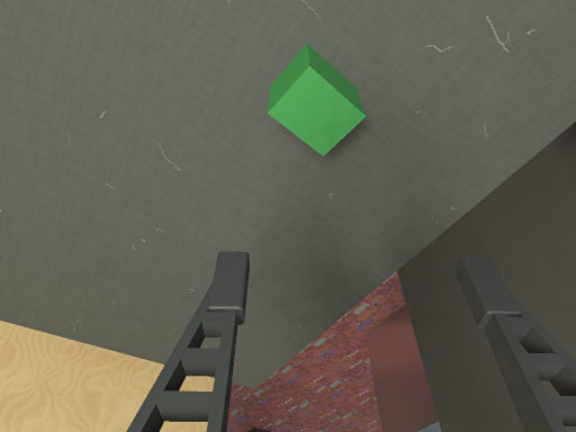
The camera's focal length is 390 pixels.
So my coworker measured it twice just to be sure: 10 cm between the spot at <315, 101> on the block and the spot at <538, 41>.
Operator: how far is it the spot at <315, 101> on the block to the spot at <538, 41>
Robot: 10 cm
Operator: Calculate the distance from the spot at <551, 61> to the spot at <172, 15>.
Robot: 16.4 cm
